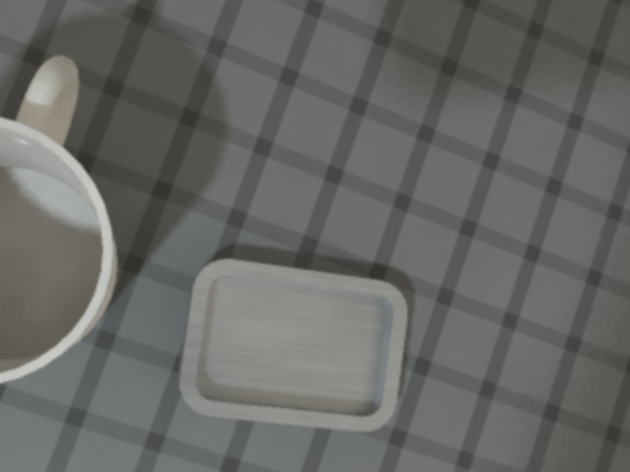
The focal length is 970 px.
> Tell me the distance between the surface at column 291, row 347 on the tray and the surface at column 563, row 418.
About 15 centimeters
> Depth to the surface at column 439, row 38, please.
About 49 centimeters
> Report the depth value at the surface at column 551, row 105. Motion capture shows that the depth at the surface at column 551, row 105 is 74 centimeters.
74 centimeters
